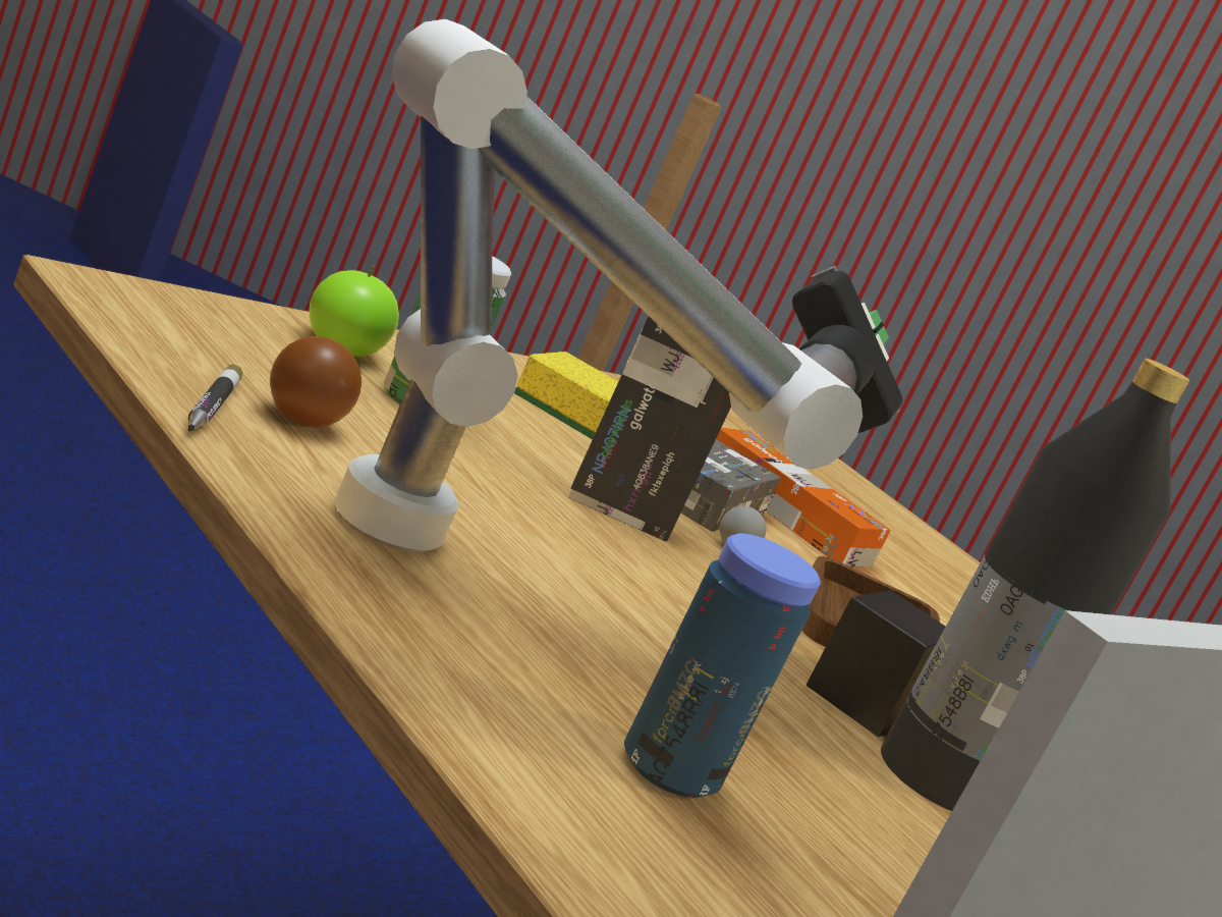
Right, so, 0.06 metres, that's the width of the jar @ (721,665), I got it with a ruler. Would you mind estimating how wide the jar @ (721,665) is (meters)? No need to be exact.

0.06

